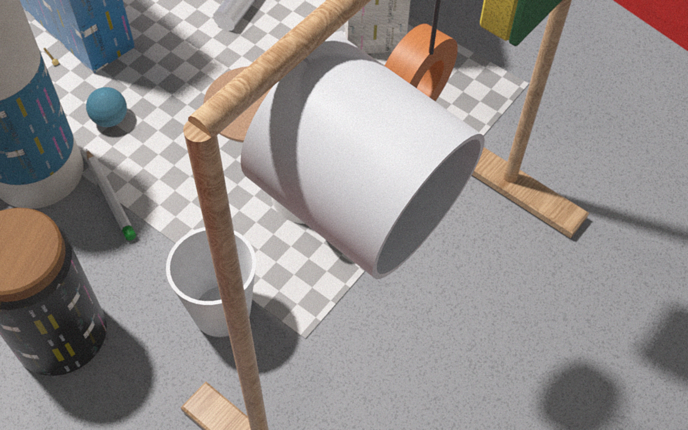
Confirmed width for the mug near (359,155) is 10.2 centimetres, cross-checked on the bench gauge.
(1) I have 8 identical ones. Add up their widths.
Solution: 81.6 centimetres.
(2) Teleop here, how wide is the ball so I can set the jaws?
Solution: 5 centimetres.
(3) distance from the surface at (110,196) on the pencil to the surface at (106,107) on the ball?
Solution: 12.1 centimetres.
